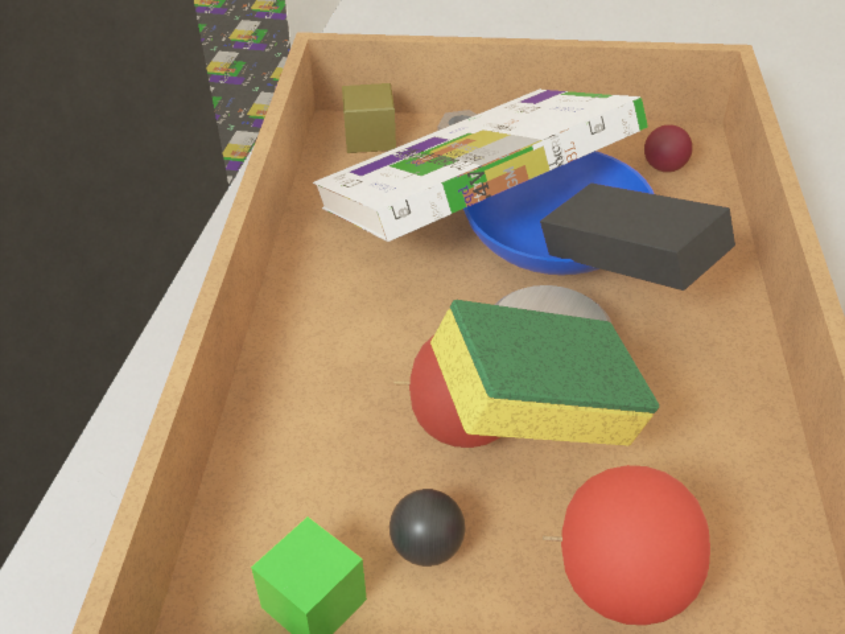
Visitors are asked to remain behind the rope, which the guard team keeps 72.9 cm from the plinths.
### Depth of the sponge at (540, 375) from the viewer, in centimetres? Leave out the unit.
50.4

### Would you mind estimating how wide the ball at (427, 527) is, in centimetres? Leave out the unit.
4.1

